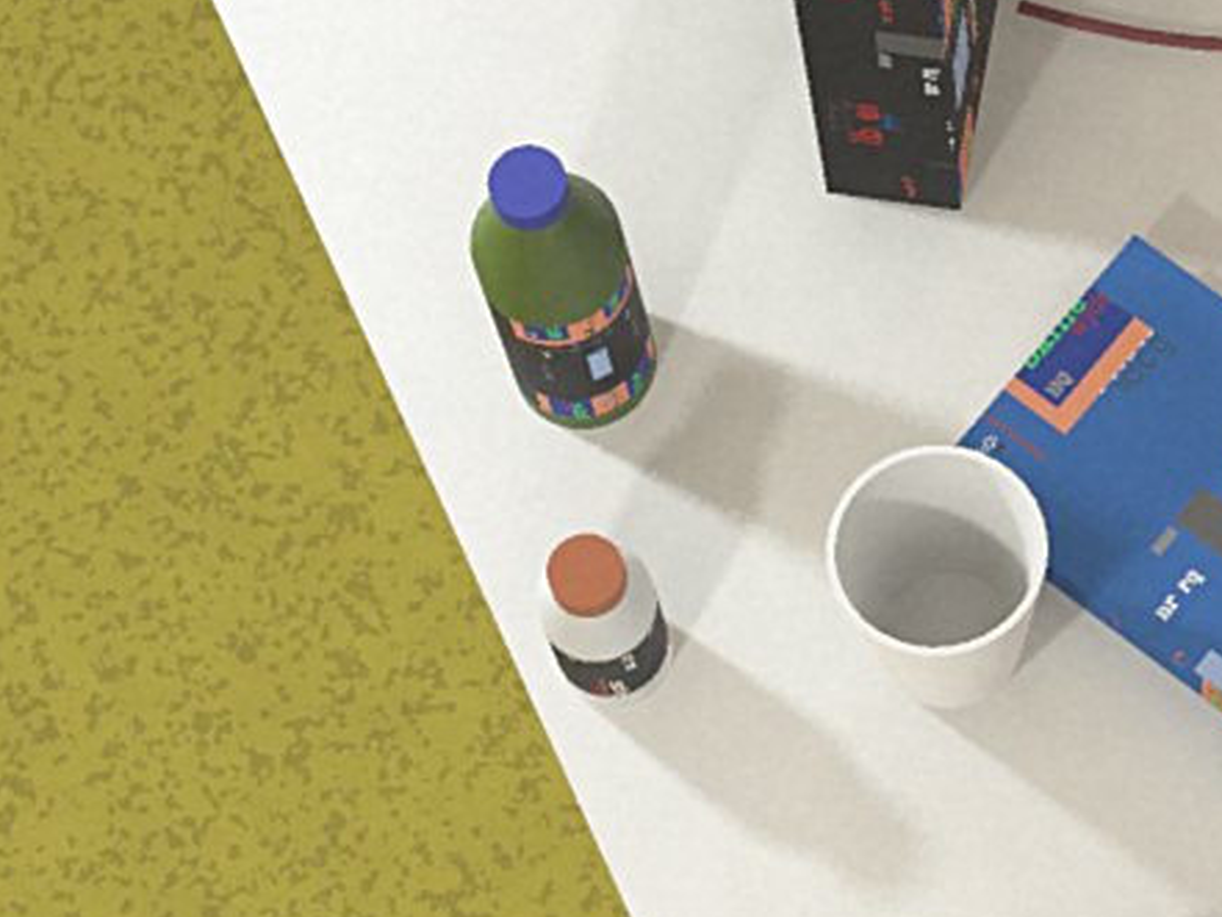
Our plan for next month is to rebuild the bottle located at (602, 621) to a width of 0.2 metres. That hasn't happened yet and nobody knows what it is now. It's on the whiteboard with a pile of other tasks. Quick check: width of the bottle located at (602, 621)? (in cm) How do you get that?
Depth ~ 177.8 cm
Opposite edges: (546, 638), (659, 601)
Size in the image = sqrt((659 - 546)**2 + (638 - 601)**2) = 119 px
Focal length ~ 4600 px
Actual size = depth * size in the image / focal length = 177.8 * 119 / 4600 = 4.6 cm
